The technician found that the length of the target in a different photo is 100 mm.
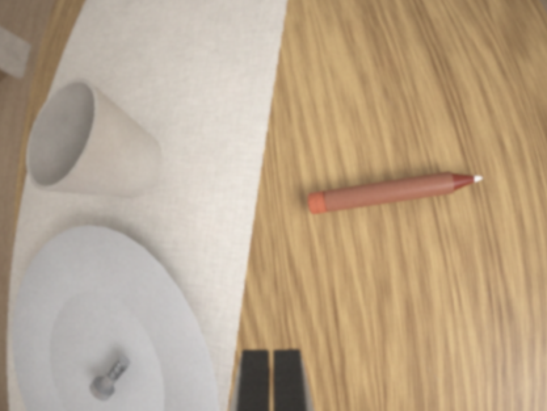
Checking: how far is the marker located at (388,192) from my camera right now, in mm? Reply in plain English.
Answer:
The marker located at (388,192) sits 191 mm from the camera.
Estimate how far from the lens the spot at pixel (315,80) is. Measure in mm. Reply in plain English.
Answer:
Seen from the camera, the spot at pixel (315,80) lies at a depth of 233 mm.
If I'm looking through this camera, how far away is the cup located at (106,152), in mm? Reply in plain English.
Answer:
Seen from the camera, the cup located at (106,152) lies at a depth of 197 mm.
